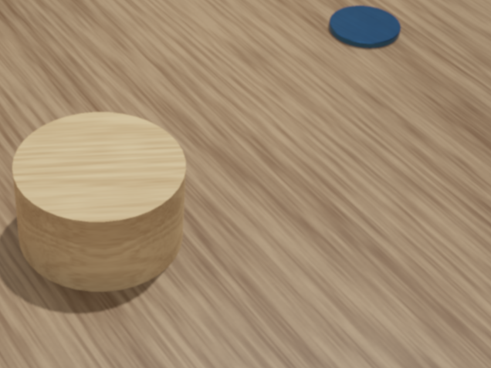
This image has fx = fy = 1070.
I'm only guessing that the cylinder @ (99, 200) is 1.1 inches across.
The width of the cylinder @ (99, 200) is 1.5 inches.
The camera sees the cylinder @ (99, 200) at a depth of 9.1 inches.
